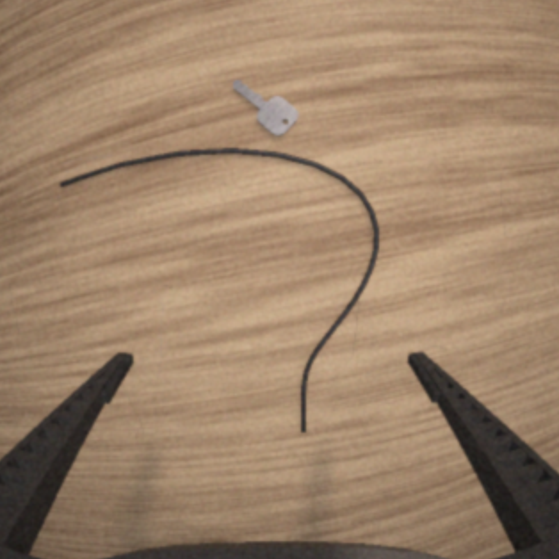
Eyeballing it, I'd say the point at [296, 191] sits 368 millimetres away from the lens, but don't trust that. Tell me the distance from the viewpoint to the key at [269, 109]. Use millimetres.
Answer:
About 225 millimetres from the camera.
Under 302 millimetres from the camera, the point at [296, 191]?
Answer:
Yes
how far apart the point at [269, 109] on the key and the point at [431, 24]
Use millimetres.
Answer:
It's about 139 millimetres.
